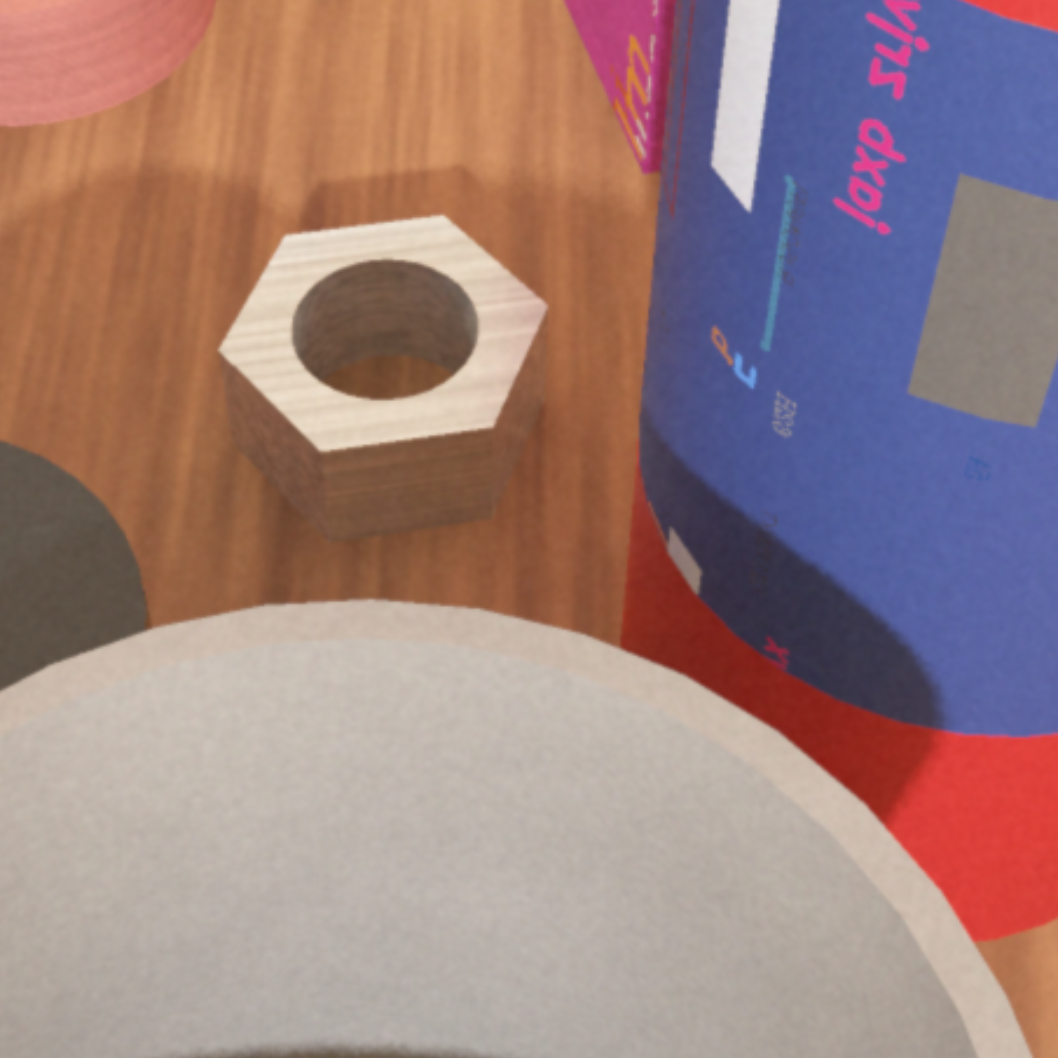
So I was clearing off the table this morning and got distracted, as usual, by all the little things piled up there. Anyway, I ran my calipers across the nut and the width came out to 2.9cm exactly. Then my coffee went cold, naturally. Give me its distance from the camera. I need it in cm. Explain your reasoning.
True span: about 2.9 cm (from the question)
Opposite edges: (227, 399), (543, 358)
Span in the image = sqrt((543 - 227)^2 + (399 - 358)^2) = 319 px
Focal length: about 2120 px
Depth = focal length * true span / span in the image = 2120 * 2.9 / 319 = 19.3 cm
